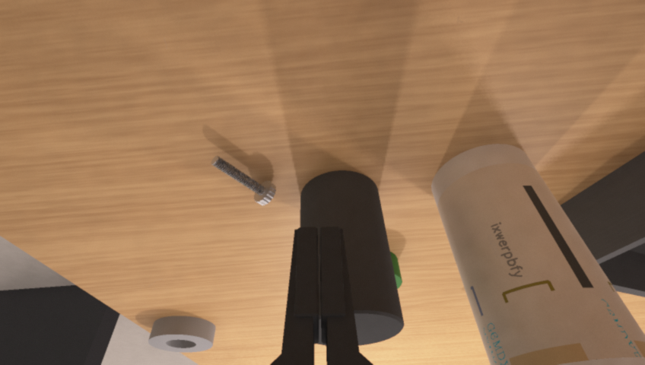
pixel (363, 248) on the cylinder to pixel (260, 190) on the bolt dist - 7 cm
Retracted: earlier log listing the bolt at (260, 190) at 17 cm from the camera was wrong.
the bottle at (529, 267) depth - 13 cm
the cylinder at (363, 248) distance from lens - 16 cm
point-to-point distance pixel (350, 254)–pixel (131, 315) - 31 cm
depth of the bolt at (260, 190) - 19 cm
